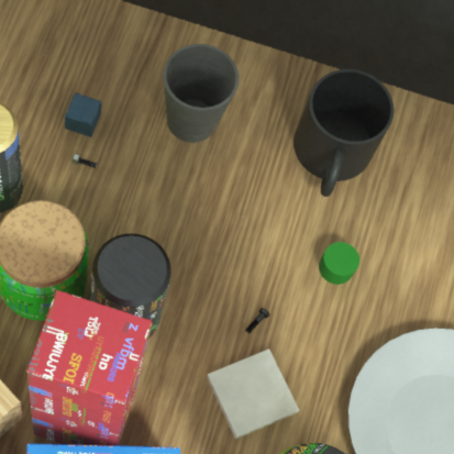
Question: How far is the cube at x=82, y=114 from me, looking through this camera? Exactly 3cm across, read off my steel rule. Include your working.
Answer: Physical size = 3.0 cm (your figure)
Opposite edges: (68, 110), (98, 120)
Apparent size = √((98 - 68)² + (120 - 110)²) = 32 px
Focal length ≈ 1160 px
Distance = focal length · physical size / apparent size = 1160 · 3.0 / 32 = 108.8 cm
